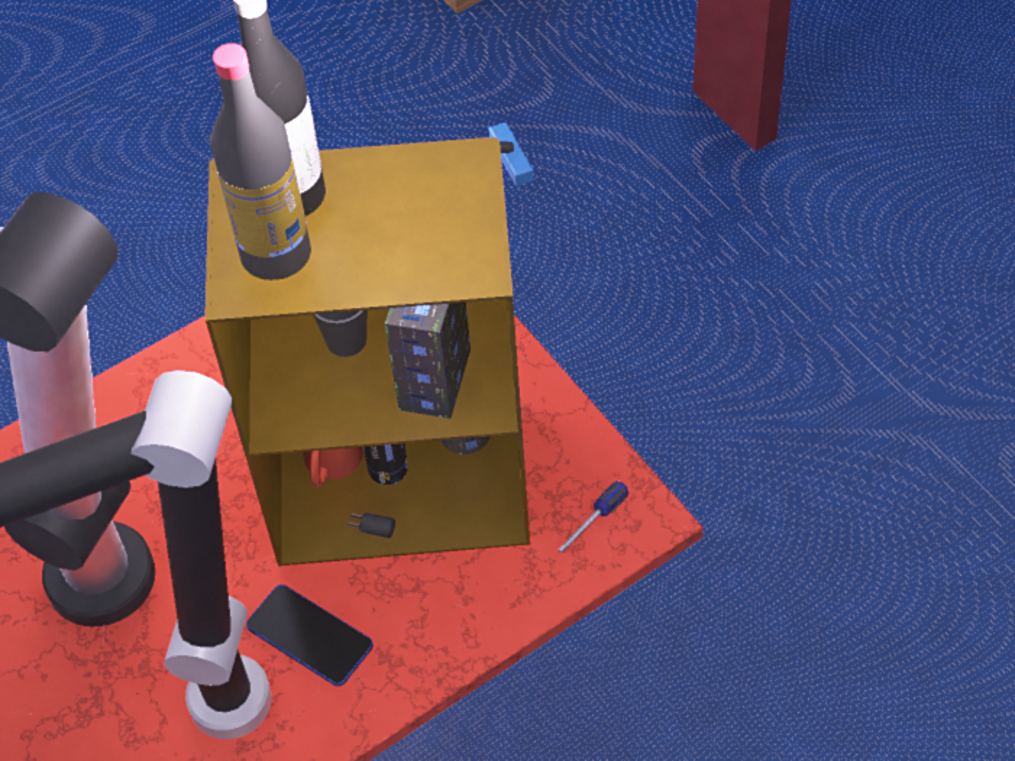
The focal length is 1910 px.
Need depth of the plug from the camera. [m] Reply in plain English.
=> About 2.43 metres from the camera.
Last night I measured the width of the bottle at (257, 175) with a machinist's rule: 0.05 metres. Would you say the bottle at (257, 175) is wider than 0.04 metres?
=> Yep.
